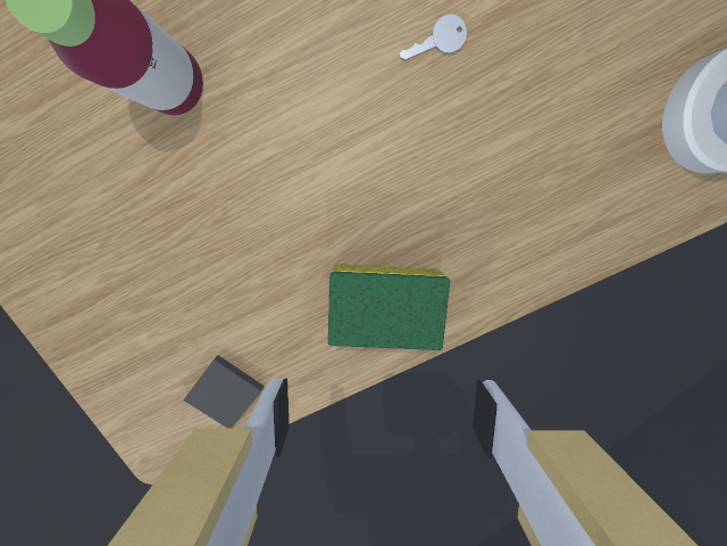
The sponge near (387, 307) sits 24.8 cm from the camera.
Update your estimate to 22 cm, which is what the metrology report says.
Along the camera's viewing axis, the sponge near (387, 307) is 22 cm out.
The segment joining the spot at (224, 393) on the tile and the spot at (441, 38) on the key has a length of 30.1 cm.
